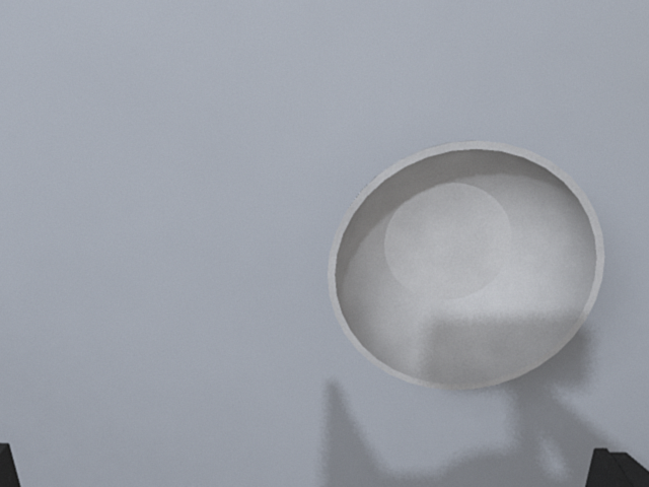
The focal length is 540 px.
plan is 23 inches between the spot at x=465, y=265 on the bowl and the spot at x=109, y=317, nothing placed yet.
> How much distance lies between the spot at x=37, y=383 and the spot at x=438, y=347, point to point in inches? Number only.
8.5
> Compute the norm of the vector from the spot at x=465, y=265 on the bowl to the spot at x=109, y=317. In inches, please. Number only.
7.1
